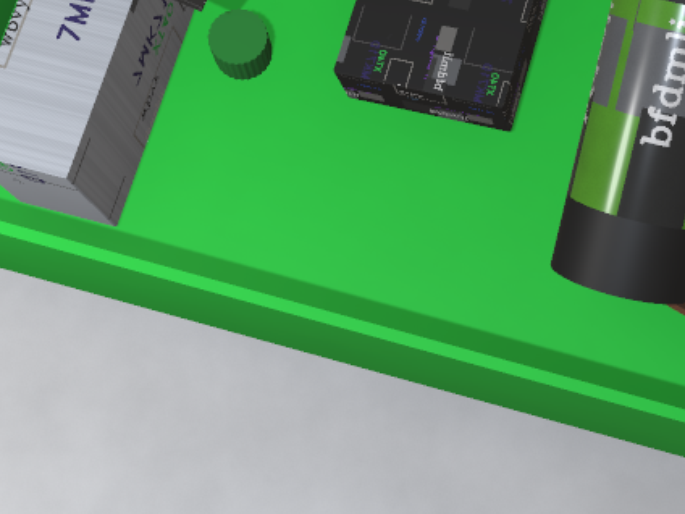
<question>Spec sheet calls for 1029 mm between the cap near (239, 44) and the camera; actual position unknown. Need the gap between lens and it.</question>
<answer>About 859 mm.</answer>
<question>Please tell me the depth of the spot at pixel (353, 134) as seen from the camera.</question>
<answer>About 871 mm.</answer>
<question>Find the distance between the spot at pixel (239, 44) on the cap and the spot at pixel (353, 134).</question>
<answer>About 84 mm.</answer>
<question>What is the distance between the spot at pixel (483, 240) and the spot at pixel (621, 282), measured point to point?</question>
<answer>About 135 mm.</answer>
